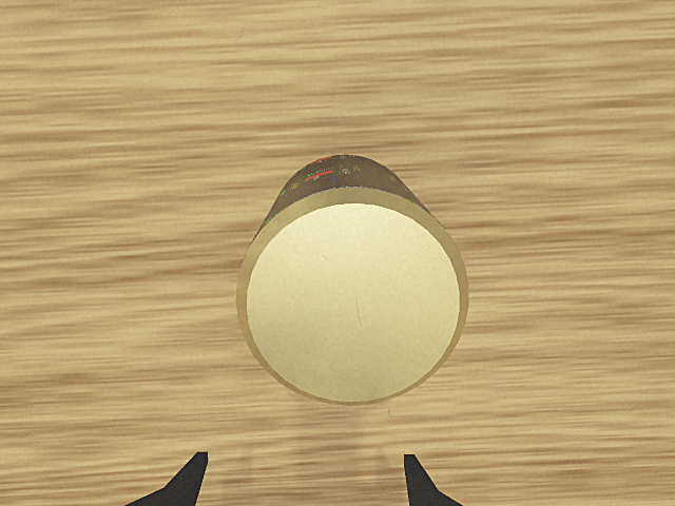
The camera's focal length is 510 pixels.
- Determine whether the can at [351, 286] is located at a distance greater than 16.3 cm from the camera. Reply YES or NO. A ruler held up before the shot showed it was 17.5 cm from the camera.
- YES.
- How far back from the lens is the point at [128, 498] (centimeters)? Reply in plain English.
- The point at [128, 498] sits 34.7 cm from the camera.
